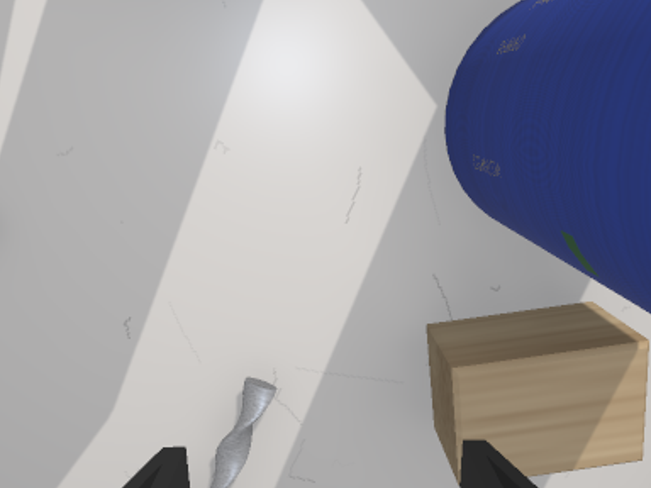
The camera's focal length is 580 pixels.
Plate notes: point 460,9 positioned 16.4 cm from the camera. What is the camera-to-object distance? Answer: 16.4 cm from the camera.
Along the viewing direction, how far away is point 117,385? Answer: The camera is 18.5 cm from point 117,385.
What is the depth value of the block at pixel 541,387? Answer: Depth: 15.3 cm.
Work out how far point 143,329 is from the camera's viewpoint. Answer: It's 18.1 cm away.
